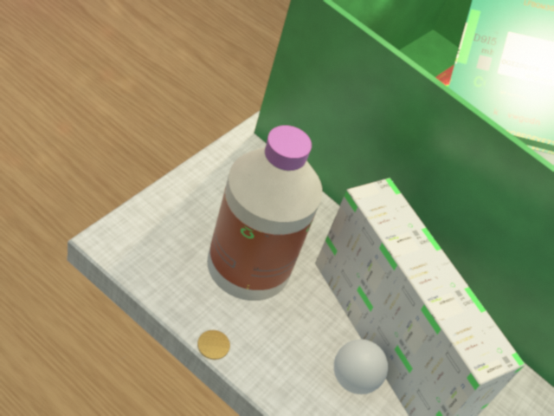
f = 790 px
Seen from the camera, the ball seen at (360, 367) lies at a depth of 0.566 m.
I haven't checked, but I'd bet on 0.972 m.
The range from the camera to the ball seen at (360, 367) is 0.566 m.
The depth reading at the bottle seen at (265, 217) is 0.548 m.
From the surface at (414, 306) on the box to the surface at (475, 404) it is 0.079 m.
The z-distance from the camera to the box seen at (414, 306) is 0.55 m.
